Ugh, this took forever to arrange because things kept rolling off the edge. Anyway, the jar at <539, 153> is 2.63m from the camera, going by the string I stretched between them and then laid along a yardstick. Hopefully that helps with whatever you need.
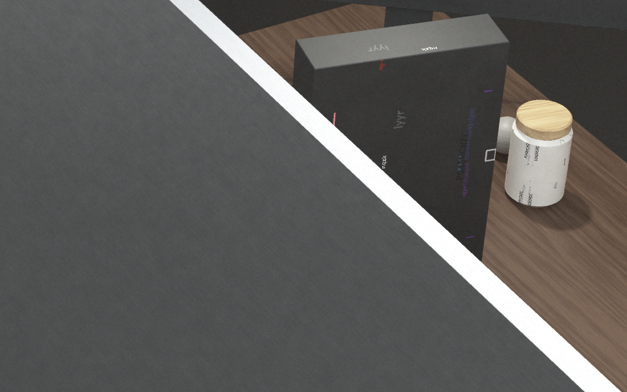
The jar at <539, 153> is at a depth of 2.63m.
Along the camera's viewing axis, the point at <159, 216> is 1.99m out.
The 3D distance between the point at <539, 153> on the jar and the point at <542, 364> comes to 1.1m.
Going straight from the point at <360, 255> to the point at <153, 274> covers 0.36m.
